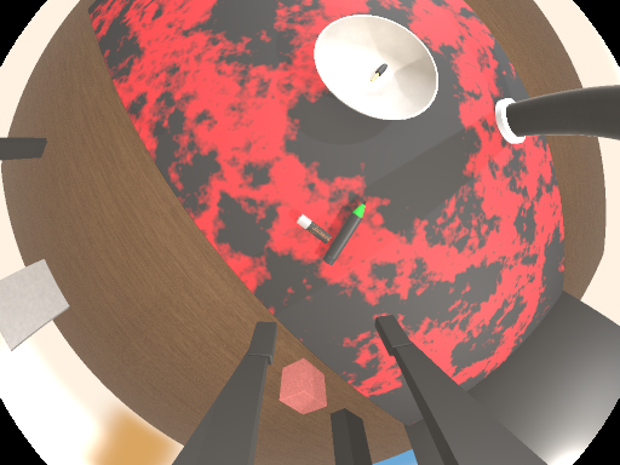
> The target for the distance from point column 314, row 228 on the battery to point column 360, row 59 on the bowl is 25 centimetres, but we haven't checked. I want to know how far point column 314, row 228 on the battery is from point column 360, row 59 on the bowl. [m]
Roughly 0.258 metres.
